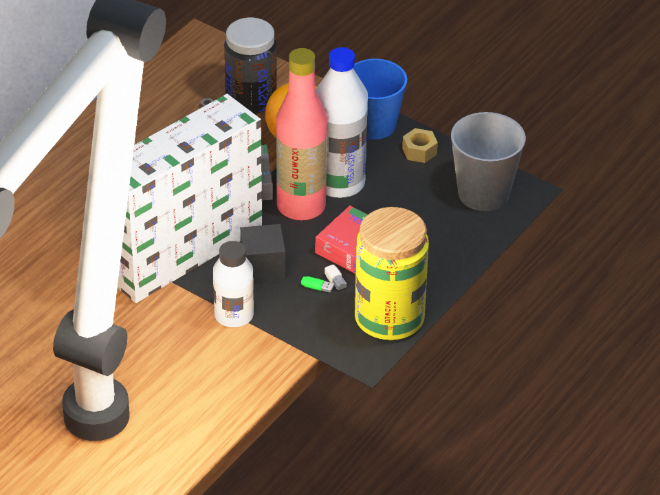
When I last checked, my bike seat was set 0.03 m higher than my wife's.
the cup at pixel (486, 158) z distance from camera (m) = 2.86
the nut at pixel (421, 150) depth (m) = 2.89
